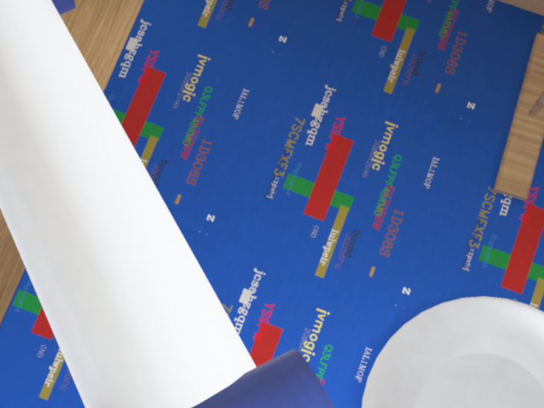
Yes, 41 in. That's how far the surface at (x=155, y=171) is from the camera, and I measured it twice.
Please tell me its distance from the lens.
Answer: 41 in
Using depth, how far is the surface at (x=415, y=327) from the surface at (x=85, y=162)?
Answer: roughly 20 in
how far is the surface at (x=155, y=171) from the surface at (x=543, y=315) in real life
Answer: roughly 14 in
